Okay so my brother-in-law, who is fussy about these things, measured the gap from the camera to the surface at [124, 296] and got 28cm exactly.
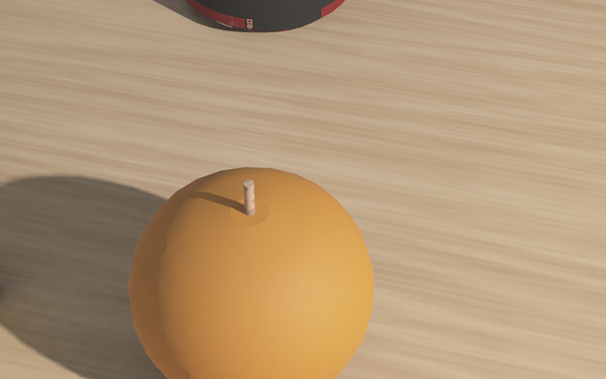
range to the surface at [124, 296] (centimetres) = 28
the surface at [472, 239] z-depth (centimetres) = 29.8
